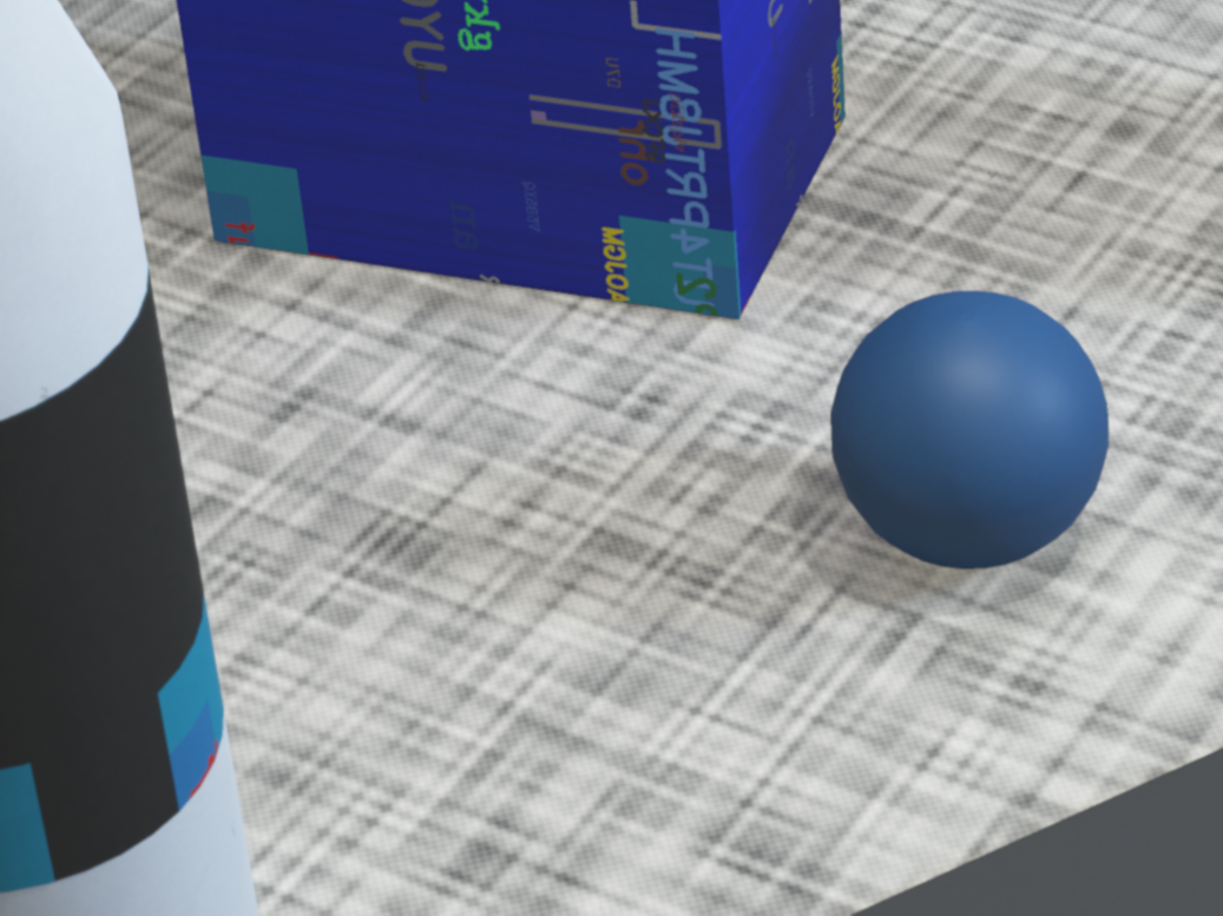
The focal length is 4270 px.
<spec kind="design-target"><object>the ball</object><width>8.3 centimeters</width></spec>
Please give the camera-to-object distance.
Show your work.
Real size ≈ 4.2 cm
Edges: (830, 429), (1108, 429)
Apparent size = 1108 − 830 = 278 px
Distance = focal length × real size / apparent size = 4270 × 4.2 / 278 = 64.5 cm
